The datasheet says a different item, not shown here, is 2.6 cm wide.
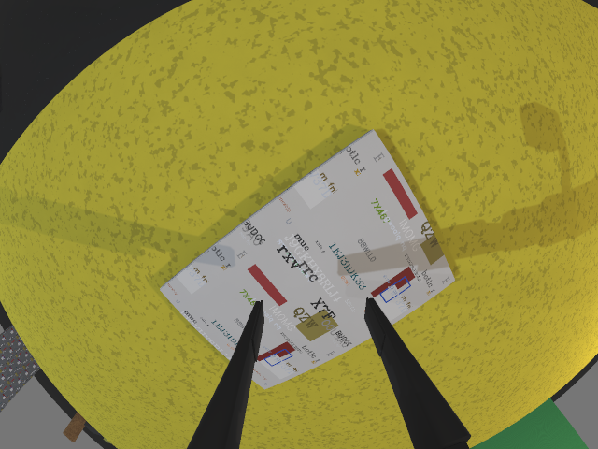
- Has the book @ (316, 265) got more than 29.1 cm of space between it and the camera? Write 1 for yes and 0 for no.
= 0
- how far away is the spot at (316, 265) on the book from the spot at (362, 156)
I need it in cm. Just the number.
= 9.6
